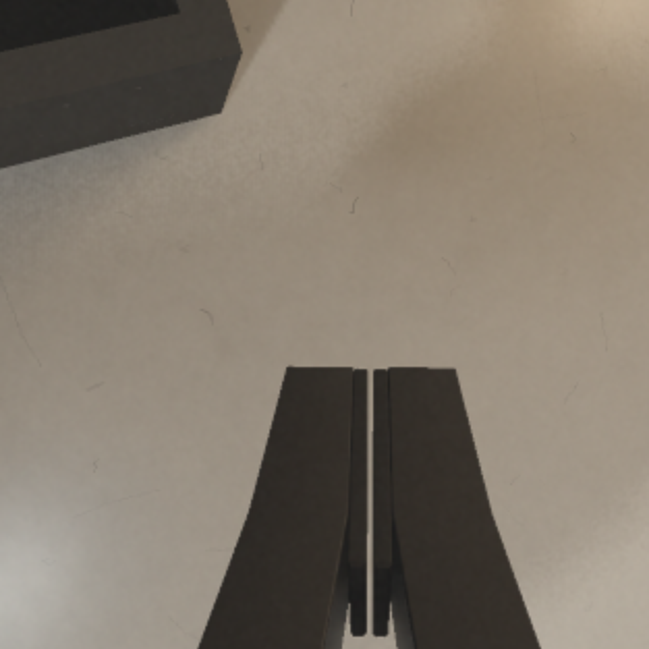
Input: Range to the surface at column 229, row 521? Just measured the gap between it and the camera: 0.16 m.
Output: 0.16 m
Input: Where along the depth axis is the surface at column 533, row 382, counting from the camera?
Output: ~0.171 m
